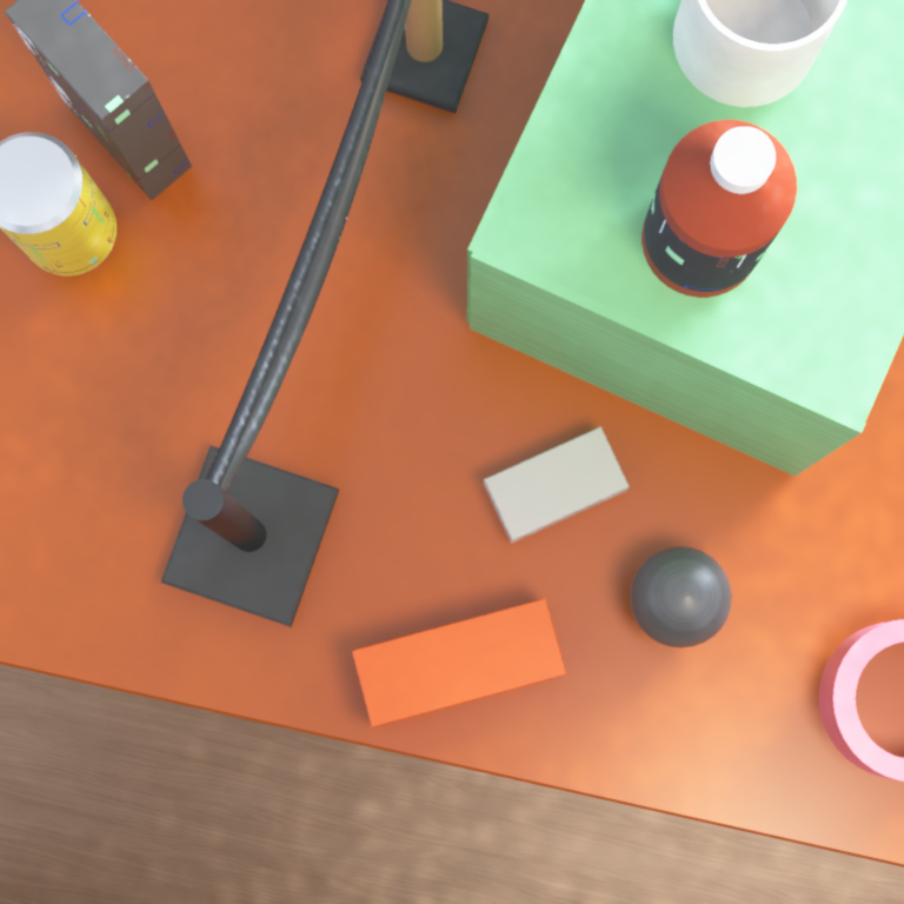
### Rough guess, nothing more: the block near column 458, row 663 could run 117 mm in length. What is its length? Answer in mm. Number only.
129

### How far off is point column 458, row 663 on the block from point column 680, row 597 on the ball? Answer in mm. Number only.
149

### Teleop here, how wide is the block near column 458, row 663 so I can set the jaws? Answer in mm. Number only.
51

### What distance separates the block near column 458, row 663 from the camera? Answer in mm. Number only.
1157

